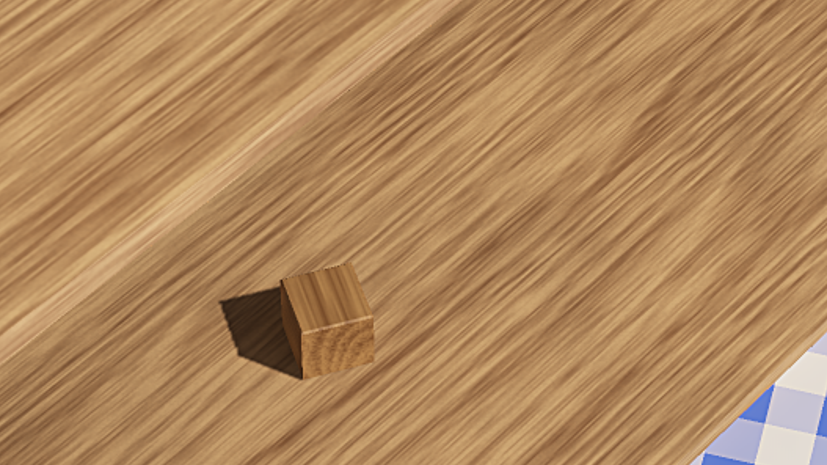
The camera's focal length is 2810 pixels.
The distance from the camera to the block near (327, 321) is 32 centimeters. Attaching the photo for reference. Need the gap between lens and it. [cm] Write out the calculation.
Distance from the camera ≈ 32.0 cm (from the question)
So the depth is 32.0 cm.
